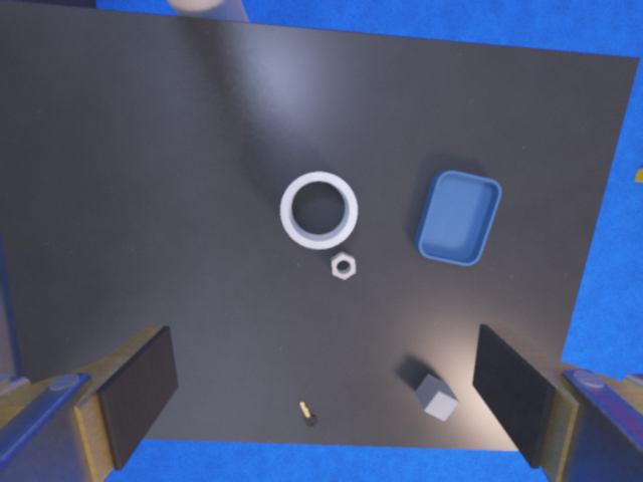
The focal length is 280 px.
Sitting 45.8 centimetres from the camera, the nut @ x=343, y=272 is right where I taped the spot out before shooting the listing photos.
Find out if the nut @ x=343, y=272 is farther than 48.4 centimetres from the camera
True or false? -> False.
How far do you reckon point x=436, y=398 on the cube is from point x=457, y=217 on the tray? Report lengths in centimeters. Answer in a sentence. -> I get 30.6 centimetres.
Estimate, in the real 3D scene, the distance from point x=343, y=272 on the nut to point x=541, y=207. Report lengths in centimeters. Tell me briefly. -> 34.2 centimetres
